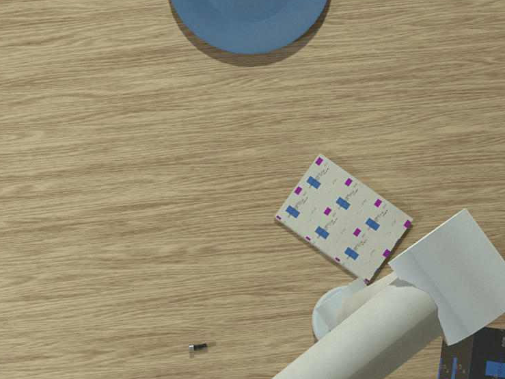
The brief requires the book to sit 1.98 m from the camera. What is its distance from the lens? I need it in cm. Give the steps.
Actual span ≈ 12.1 cm
Endpoints: (320, 250), (366, 186)
Span in the image = sqrt((366 - 320)^2 + (250 - 186)^2) = 79 px
Focal length ≈ 950 px
Depth = focal length * actual span / span in the image = 950 * 12.1 / 79 = 145.5 cm
